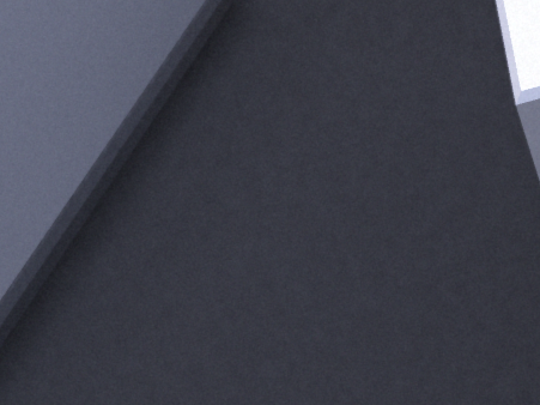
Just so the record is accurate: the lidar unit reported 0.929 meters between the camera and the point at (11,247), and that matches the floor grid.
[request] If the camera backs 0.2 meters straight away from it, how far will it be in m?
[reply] It works out to 1.129 meters.
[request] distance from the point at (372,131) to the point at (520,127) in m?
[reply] It comes to 0.036 meters.
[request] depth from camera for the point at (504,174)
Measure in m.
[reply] 0.986 meters from the camera.
